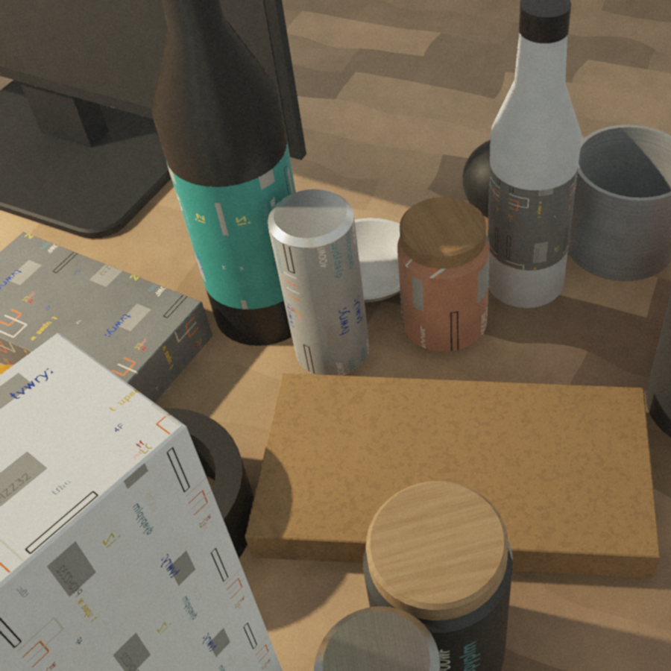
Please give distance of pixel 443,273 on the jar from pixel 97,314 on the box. 24.7 cm.
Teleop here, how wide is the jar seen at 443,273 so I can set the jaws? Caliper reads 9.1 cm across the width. 9.1 cm.
